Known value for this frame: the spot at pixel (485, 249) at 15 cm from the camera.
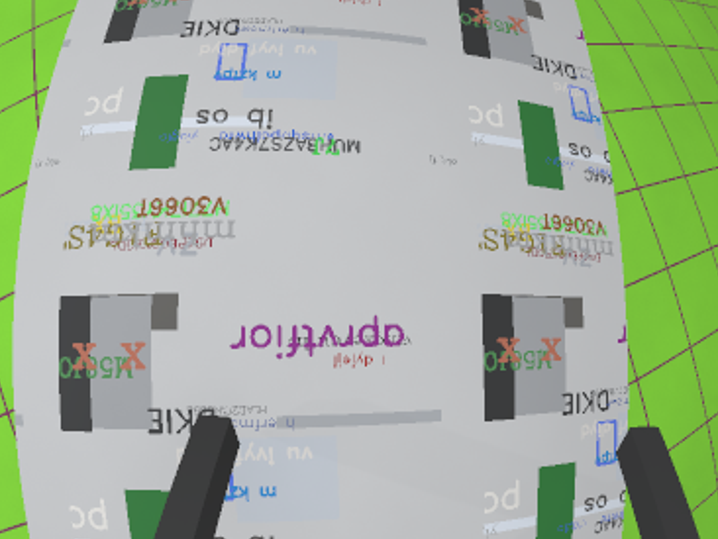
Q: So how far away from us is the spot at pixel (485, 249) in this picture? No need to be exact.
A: 15 cm
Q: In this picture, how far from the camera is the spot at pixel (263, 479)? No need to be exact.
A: approx. 13 cm
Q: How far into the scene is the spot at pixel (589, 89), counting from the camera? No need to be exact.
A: approx. 17 cm
